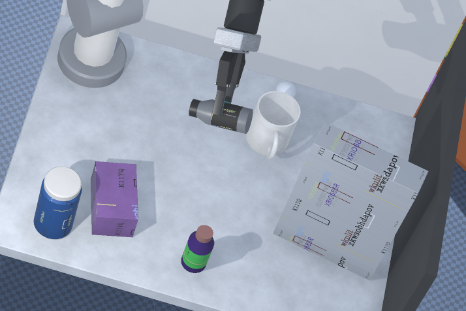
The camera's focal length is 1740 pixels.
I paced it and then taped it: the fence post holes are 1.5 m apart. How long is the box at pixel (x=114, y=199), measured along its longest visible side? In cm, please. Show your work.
Depth ~ 318.2 cm
Edges: (114, 163), (114, 236)
Size in the image = 236 - 163 = 73 px
Physical size = depth * size in the image / focal length = 318.2 * 73 / 1740 = 13.3 cm
